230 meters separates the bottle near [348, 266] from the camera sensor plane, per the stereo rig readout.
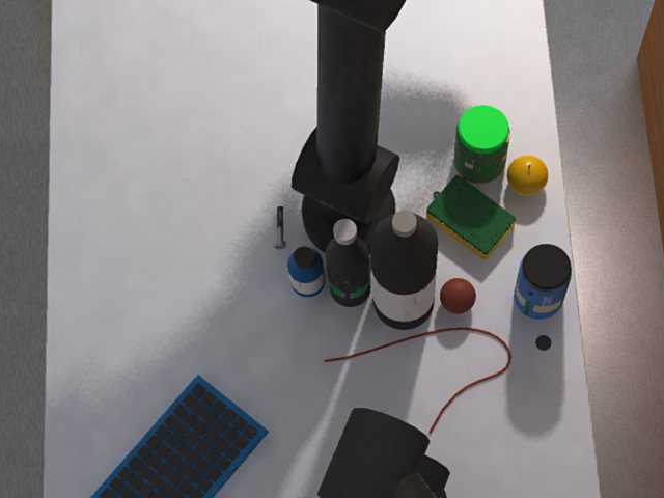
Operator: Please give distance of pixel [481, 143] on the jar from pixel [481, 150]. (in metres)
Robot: 0.01 meters
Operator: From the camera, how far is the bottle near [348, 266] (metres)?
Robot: Roughly 2.01 meters. The 230 meters figure must have the wrong number or unit.
